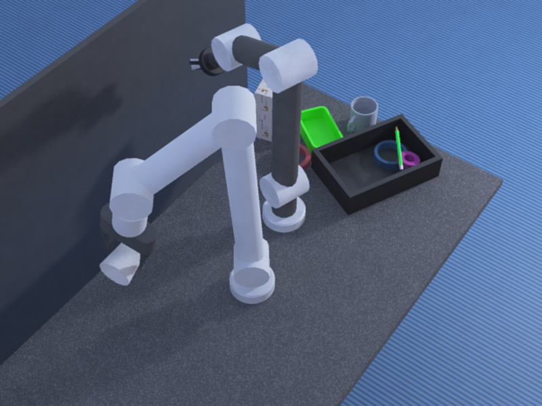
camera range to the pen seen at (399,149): 2.23 meters.
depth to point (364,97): 2.36 meters.
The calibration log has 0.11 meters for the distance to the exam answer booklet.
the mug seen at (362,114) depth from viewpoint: 2.41 meters.
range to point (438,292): 2.9 meters.
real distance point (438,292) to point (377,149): 0.83 meters.
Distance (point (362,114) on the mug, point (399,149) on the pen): 0.23 meters.
